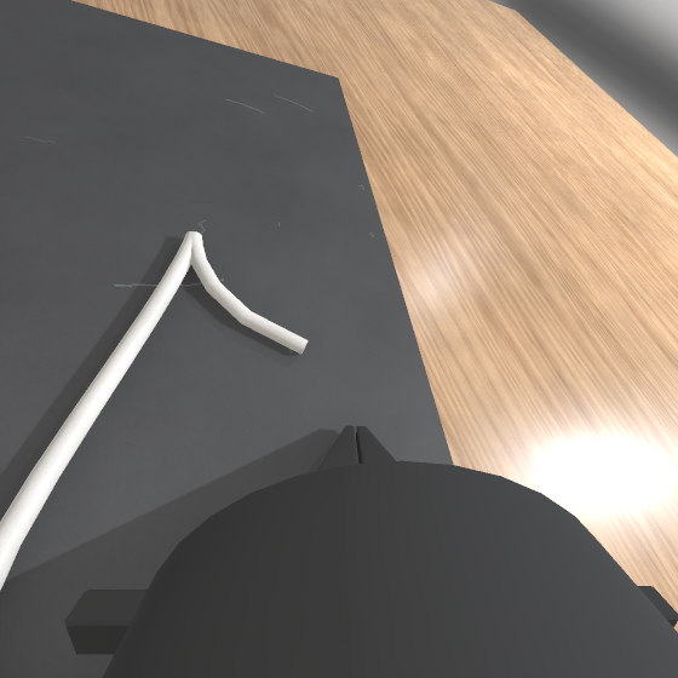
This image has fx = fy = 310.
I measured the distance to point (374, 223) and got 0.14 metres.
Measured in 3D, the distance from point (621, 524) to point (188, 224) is 0.18 metres.
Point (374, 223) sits 0.14 metres from the camera.
